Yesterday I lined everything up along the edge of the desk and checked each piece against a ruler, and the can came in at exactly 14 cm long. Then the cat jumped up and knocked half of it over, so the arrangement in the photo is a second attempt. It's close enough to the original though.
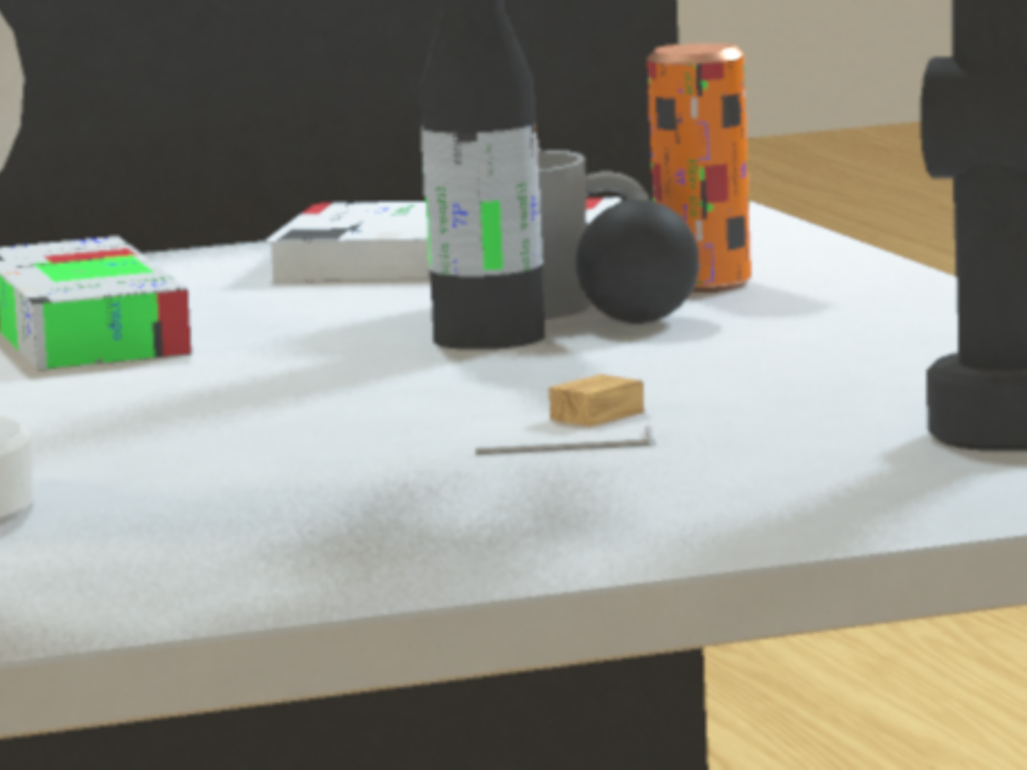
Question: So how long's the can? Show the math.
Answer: Real span ≈ 14.0 cm, as given
Answer: 14.0 cm
